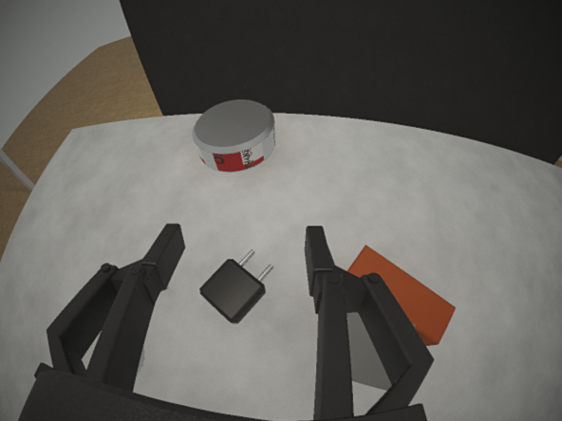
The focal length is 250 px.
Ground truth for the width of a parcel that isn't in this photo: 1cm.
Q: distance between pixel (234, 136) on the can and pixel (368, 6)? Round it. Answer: 41cm
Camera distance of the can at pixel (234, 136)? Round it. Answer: 23cm
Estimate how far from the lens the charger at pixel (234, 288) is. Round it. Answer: 17cm
